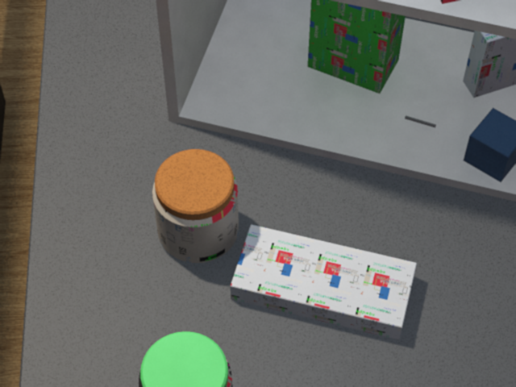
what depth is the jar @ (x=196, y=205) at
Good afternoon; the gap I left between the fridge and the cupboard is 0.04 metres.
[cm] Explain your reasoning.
True size ~ 8.4 cm
Edges: (154, 207), (237, 204)
Apparent size = sqrt((237 - 154)**2 + (207 - 204)**2) = 83 px
Focal length ~ 1130 px
Depth = focal length * true size / apparent size = 1130 * 8.4 / 83 = 114.4 cm
